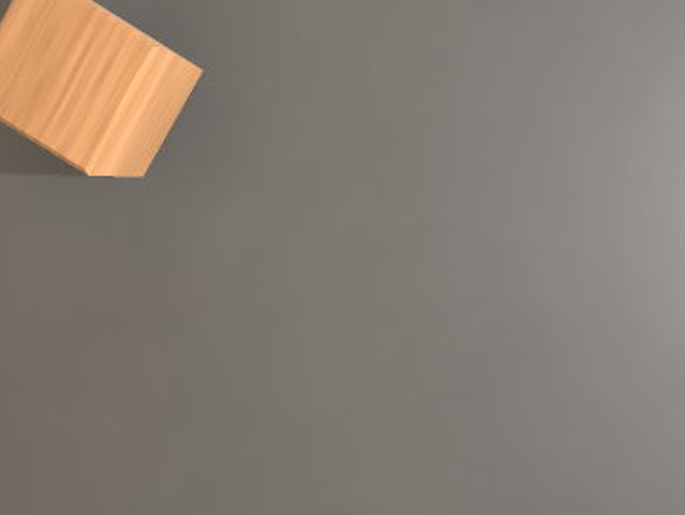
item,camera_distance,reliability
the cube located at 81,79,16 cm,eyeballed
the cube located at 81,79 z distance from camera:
20.8 cm.
